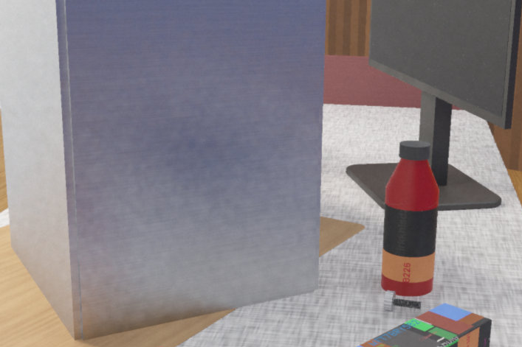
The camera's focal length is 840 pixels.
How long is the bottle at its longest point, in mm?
153 millimeters
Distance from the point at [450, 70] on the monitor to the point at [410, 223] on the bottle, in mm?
323 millimeters
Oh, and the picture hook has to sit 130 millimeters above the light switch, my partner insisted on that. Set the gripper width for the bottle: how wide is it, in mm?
51 millimeters
